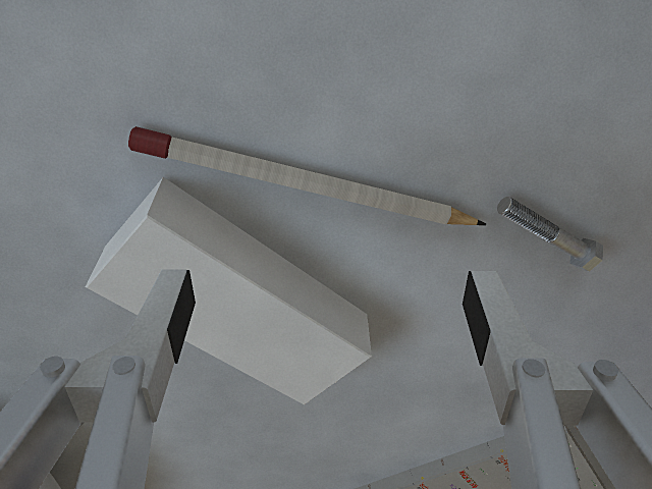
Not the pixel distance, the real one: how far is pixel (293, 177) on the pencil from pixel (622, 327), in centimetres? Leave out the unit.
18.5

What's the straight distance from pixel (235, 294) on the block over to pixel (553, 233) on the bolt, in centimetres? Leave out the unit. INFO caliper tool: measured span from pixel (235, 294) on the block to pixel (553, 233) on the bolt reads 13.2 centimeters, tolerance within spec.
13.2

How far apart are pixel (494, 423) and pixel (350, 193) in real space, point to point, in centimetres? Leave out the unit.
18.6

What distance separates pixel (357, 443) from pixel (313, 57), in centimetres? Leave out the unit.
23.2

